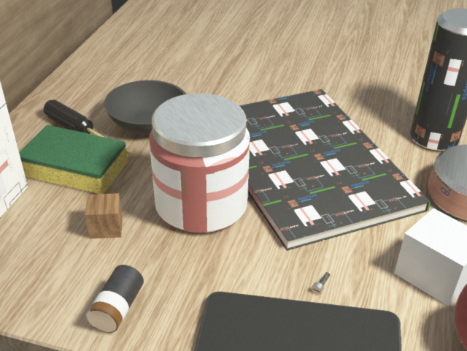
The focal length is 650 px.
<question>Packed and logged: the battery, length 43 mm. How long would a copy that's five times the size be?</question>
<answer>215 mm.</answer>
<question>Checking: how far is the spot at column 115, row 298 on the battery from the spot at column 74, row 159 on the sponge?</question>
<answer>Approximately 145 mm.</answer>
